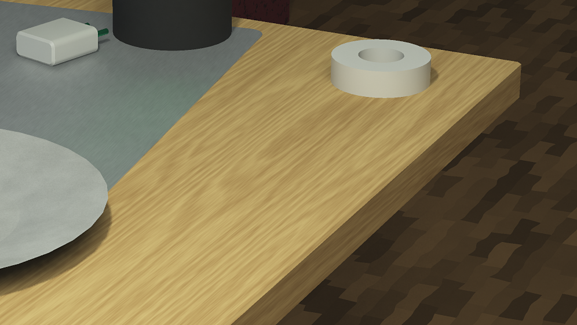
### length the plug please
about 0.06 m

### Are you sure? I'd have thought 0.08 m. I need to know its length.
about 0.06 m

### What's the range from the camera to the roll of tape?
about 1.53 m

